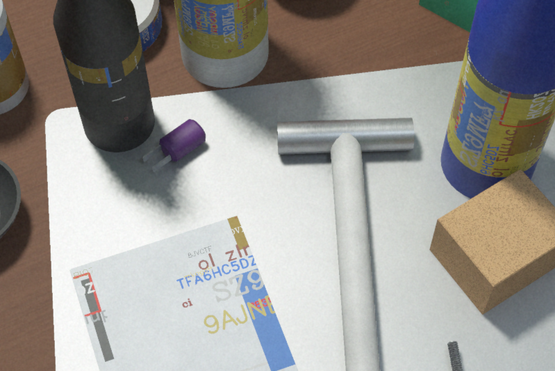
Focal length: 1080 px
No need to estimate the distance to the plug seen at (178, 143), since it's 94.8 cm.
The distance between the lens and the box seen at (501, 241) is 85.9 cm.
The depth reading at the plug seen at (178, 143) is 94.8 cm.
